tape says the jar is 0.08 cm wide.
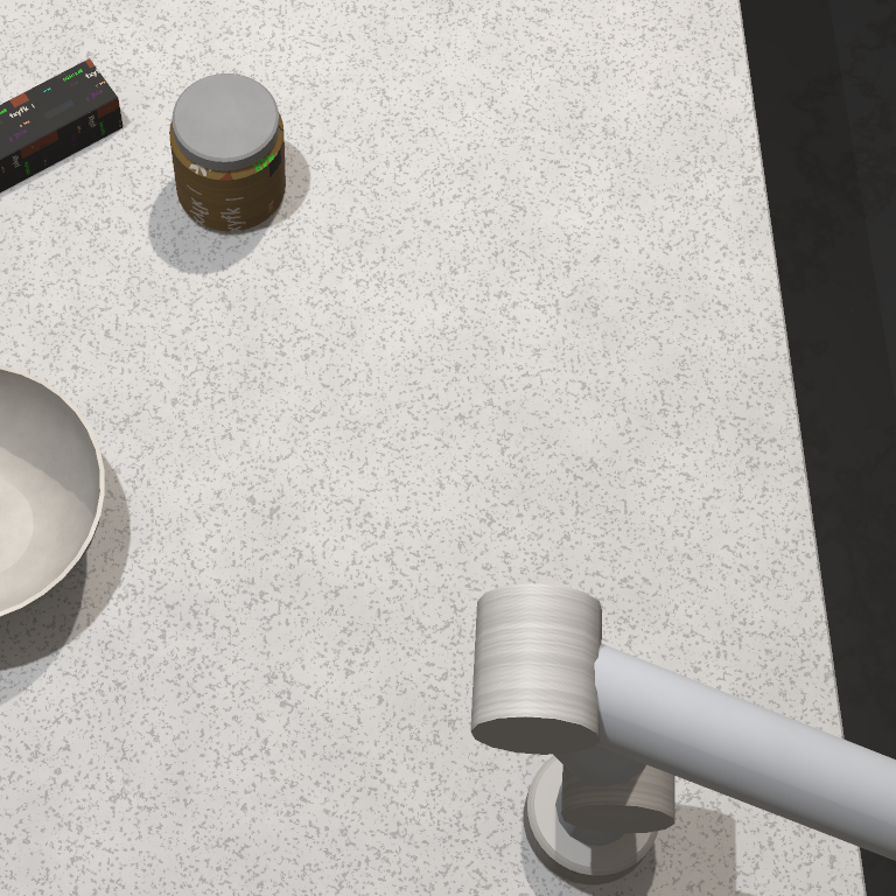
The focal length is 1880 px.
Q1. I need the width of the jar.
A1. I think there's been a mix-up: it looks like 0.08 metres, not 0.08 cm.

